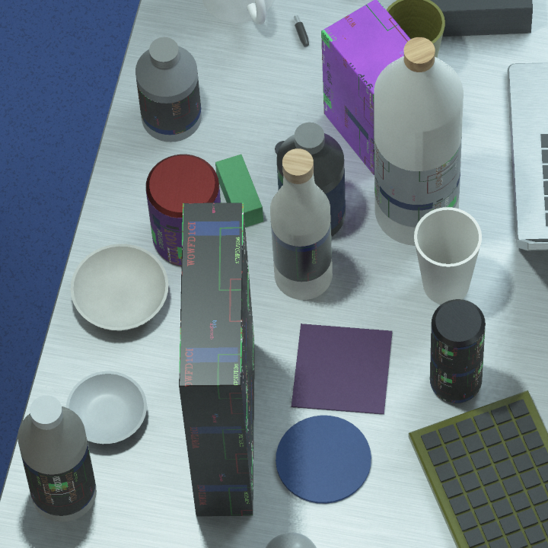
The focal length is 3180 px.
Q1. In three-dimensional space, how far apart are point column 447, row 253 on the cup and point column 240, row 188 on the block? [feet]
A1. approximately 0.7 ft

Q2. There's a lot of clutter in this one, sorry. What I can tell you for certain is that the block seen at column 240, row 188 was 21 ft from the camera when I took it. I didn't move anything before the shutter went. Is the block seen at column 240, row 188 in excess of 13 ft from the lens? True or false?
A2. true

